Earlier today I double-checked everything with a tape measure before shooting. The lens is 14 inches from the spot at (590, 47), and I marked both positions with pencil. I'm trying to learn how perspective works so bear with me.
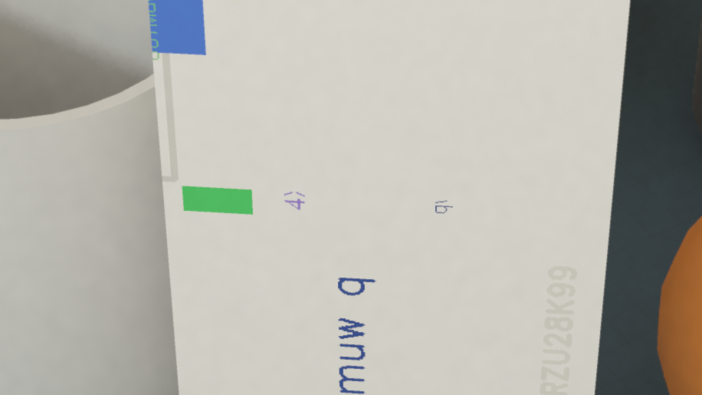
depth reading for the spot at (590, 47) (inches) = 14
